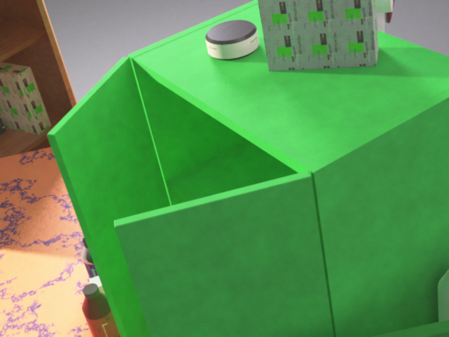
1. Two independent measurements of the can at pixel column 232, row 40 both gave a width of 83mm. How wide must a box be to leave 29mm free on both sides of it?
That would be 141mm.
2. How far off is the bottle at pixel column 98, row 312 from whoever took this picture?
The camera is 1429mm from the bottle at pixel column 98, row 312.
